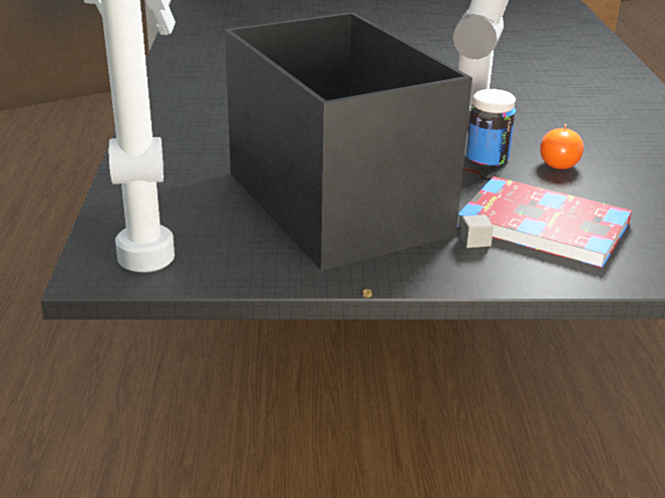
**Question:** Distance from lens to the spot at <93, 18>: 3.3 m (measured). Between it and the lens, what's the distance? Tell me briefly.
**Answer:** 3.3 m.

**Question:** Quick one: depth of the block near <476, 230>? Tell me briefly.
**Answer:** 1.172 m.

